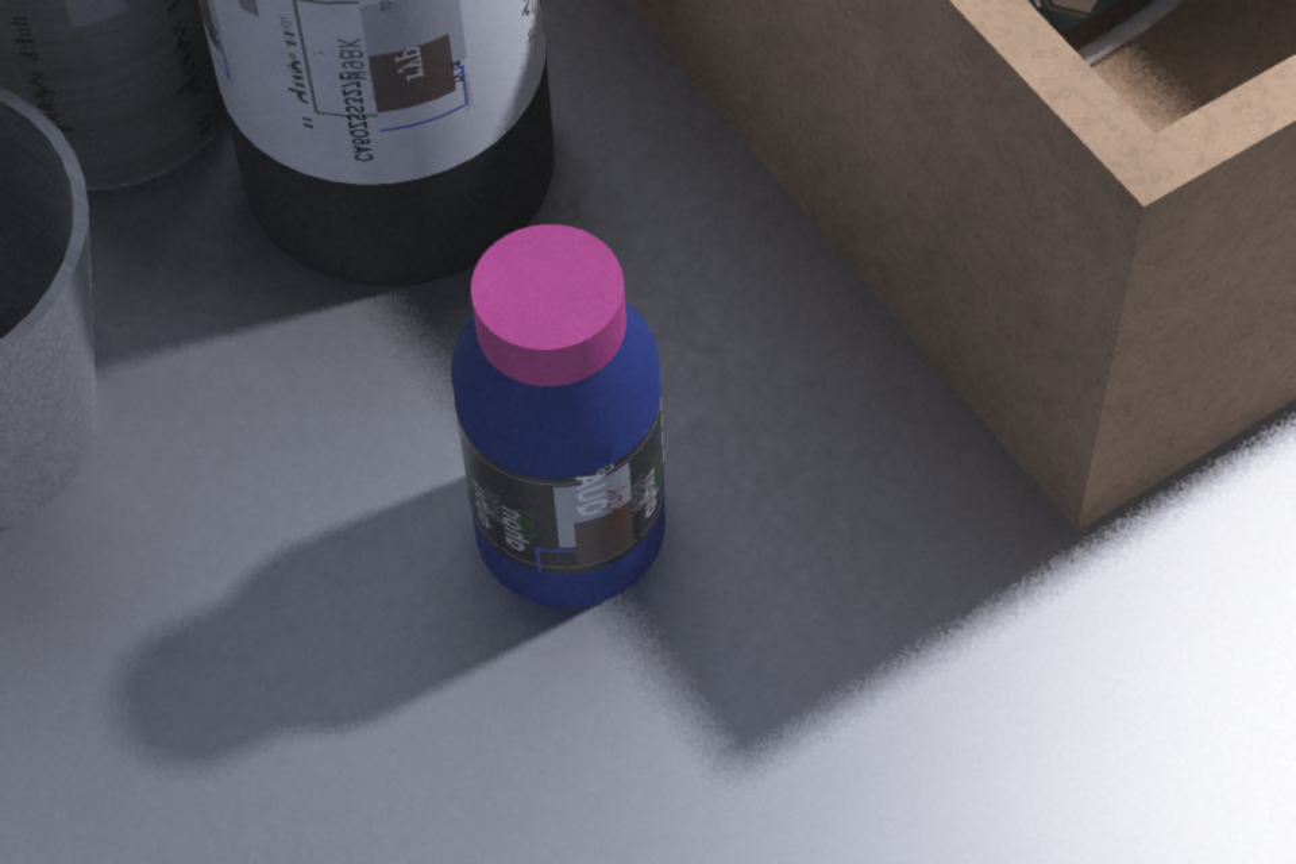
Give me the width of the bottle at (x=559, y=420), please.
4cm
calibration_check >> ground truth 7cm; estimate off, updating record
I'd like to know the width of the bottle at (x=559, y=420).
7cm
